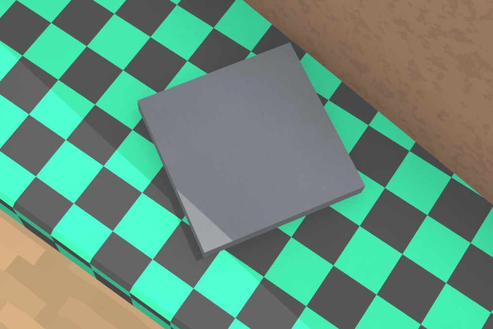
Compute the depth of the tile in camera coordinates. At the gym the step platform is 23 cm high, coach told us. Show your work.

Physical size ≈ 6.3 cm
Endpoints: (169, 179), (327, 114)
Size in pixels = √((327 − 169)² + (179 − 114)²) = 171 px
Focal length ≈ 830 px
Distance from the camera = focal length × physical size / size in pixels = 830 × 6.3 / 171 = 30.6 cm
